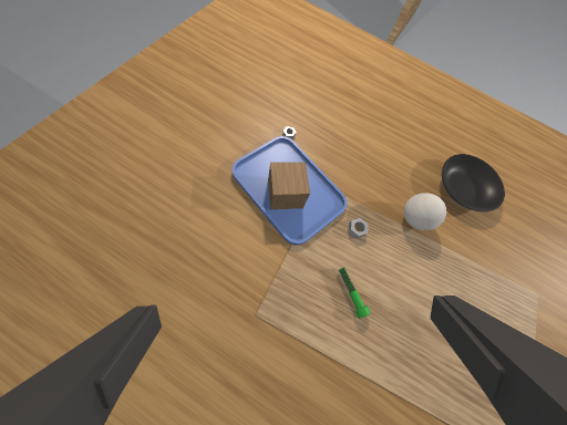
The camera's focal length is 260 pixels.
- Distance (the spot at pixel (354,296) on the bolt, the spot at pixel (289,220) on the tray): 13.8 cm.
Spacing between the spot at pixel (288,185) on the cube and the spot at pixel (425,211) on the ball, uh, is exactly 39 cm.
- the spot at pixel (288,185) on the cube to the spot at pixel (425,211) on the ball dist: 39 cm.
